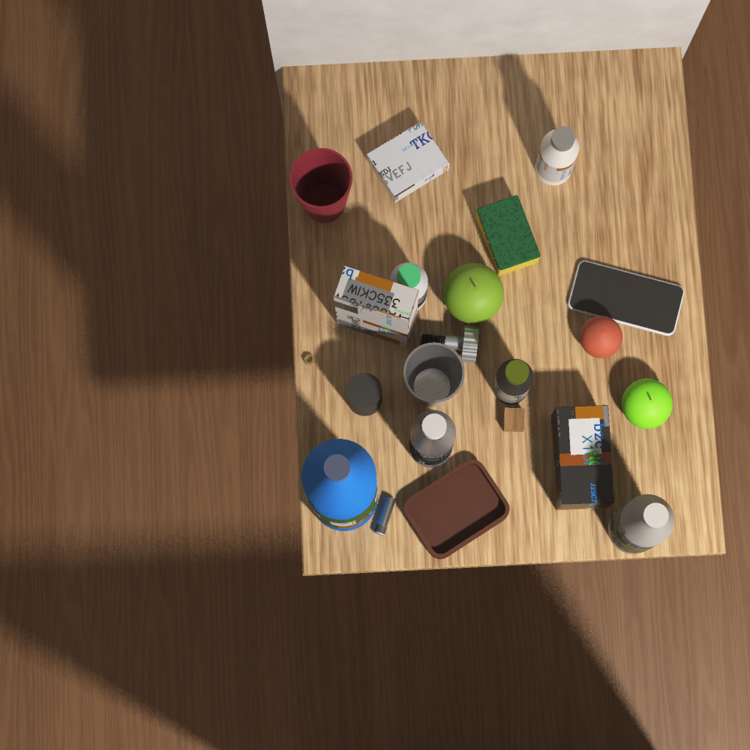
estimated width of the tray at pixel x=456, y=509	0.12 m.
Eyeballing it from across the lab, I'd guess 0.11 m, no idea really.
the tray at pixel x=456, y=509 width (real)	0.12 m.
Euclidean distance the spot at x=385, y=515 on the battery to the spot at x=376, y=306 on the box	0.29 m.
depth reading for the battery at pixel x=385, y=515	2.13 m.
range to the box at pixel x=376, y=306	2.02 m.
